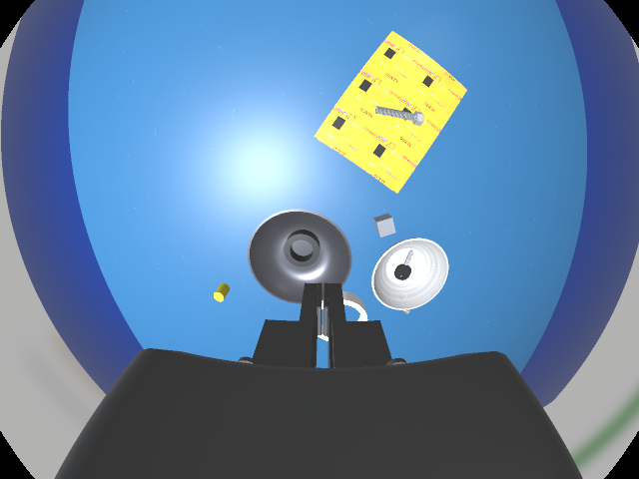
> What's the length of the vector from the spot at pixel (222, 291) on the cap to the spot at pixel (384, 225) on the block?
26.6 centimetres
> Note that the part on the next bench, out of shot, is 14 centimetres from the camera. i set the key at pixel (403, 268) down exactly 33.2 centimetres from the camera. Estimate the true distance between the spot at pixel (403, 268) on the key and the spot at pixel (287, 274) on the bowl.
17.7 centimetres
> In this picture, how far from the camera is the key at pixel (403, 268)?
33.2 centimetres
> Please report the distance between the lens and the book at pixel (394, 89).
22.7 centimetres
